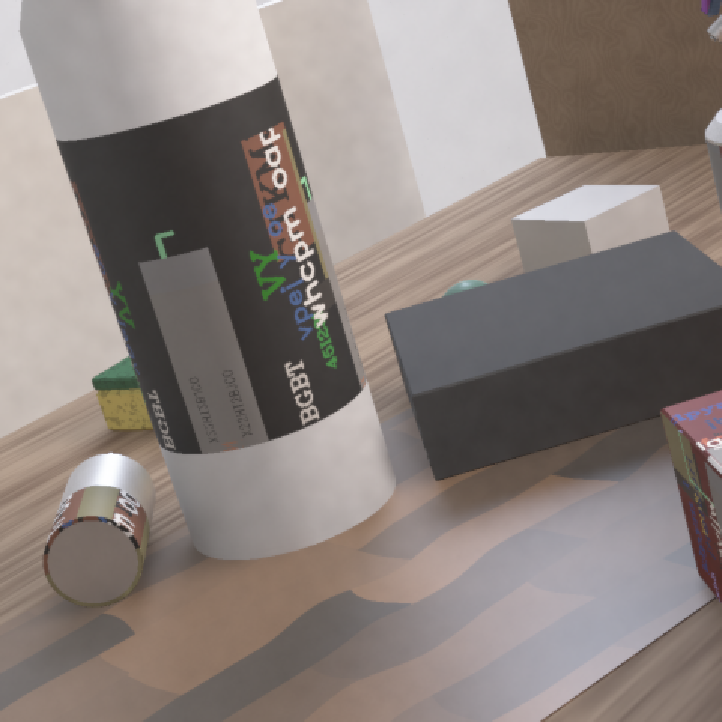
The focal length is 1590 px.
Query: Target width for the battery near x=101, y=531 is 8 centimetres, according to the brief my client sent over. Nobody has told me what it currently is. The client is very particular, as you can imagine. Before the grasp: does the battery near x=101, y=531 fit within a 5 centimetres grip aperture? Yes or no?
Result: yes
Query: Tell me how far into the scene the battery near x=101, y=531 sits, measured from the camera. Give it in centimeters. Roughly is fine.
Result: approximately 53 centimetres
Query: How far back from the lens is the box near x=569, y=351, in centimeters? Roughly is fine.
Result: approximately 55 centimetres
